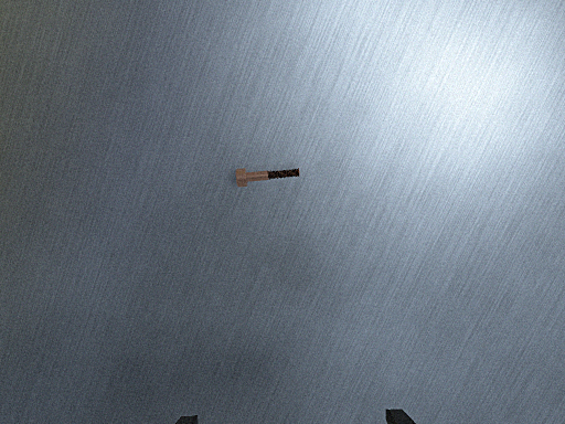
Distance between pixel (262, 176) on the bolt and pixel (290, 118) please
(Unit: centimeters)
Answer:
Approximately 3.2 centimetres
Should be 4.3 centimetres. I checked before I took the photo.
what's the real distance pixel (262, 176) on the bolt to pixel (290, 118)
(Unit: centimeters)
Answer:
4.3 centimetres
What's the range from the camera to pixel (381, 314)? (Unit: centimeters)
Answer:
Approximately 31.1 centimetres
